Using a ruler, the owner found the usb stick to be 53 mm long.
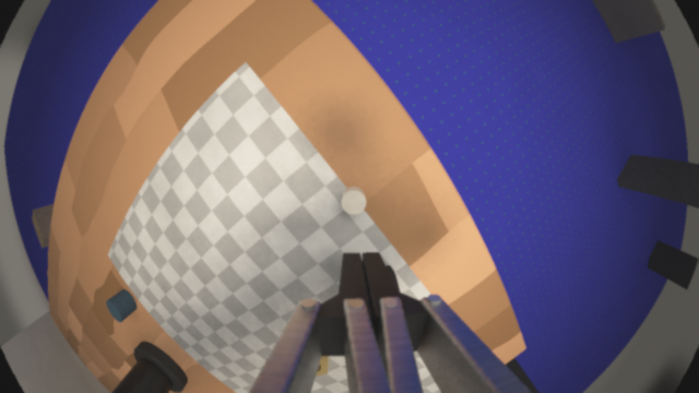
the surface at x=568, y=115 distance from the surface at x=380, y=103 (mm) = 1163
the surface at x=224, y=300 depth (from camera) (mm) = 173
